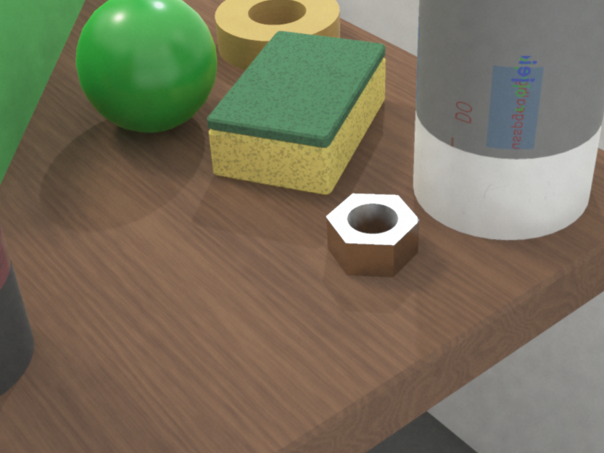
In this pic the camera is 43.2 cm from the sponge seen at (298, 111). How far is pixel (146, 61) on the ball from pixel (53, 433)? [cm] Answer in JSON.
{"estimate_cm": 17.7}
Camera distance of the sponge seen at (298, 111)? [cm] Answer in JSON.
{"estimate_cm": 43.2}
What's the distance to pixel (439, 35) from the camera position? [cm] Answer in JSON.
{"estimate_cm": 37}
